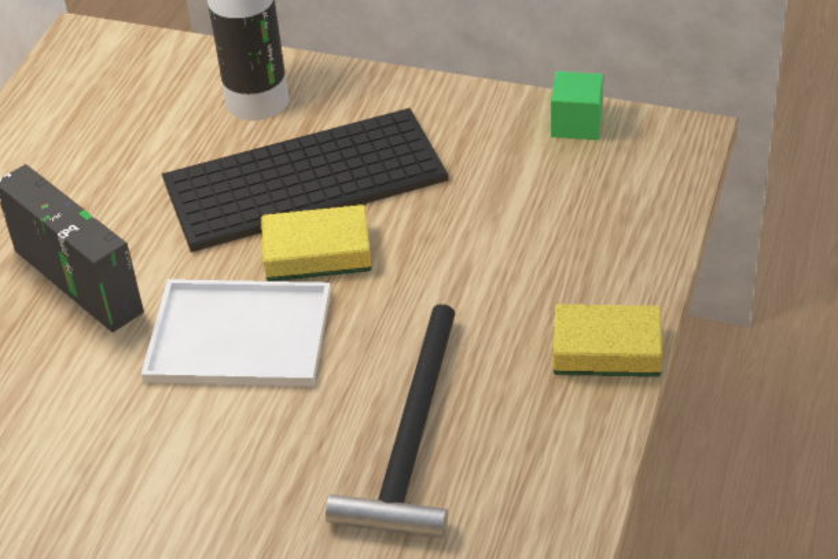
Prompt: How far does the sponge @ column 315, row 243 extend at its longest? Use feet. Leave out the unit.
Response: 0.4

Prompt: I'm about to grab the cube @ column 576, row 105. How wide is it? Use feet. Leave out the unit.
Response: 0.2

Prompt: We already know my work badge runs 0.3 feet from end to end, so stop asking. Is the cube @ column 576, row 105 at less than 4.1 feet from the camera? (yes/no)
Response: no

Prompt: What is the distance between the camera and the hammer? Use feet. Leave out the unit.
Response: 5.2

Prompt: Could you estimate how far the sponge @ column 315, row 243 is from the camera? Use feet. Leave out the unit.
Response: 5.8

